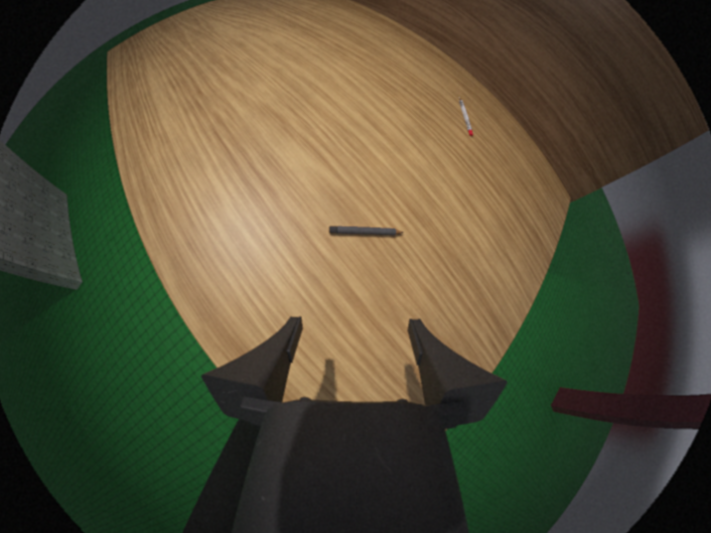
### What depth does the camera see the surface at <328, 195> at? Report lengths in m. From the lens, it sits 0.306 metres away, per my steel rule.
0.306 metres from the camera.

